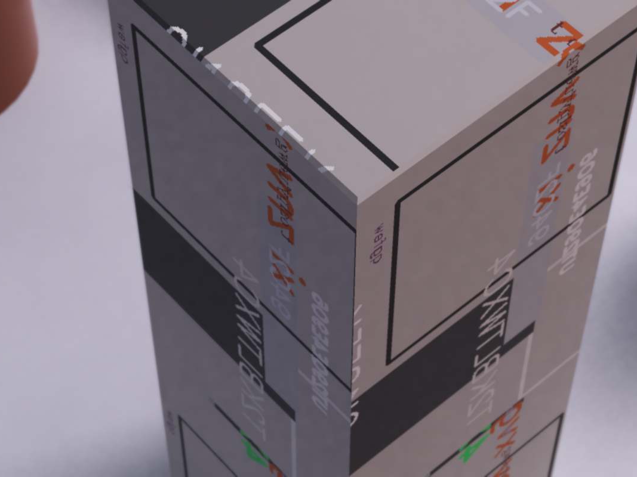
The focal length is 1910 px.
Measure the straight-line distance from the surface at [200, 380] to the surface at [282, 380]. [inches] 1.9
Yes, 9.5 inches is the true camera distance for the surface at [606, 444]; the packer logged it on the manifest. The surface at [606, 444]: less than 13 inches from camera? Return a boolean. True
